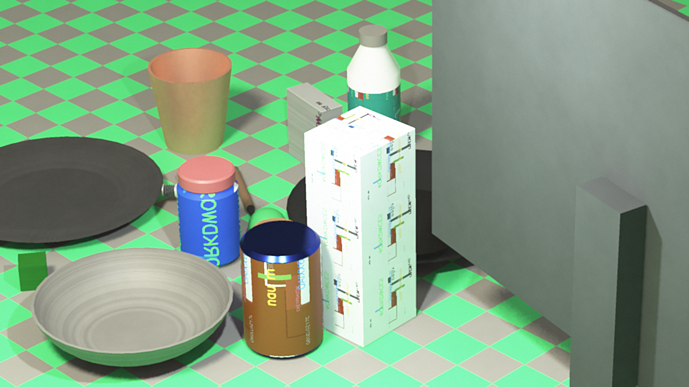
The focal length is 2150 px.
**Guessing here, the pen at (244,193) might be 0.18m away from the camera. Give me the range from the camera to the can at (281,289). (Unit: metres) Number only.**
1.94

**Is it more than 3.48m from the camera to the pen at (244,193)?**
No

